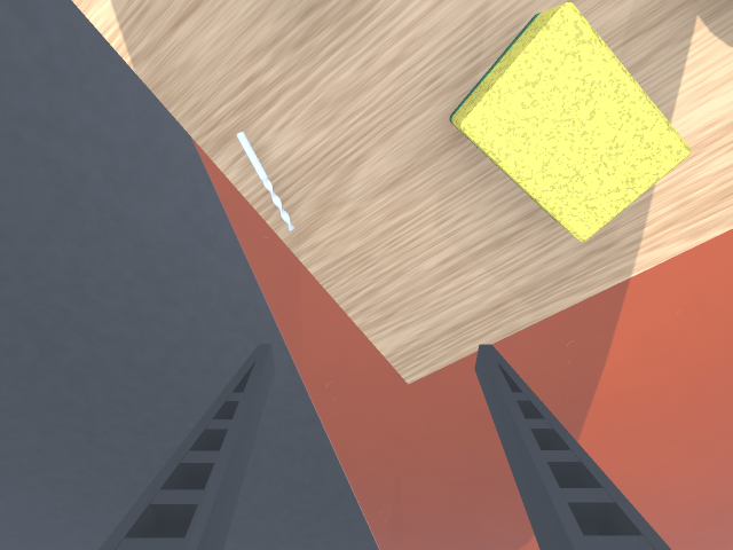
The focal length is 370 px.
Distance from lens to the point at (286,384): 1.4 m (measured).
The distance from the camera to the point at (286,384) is 1.4 m.
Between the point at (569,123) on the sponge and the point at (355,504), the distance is 2.01 m.
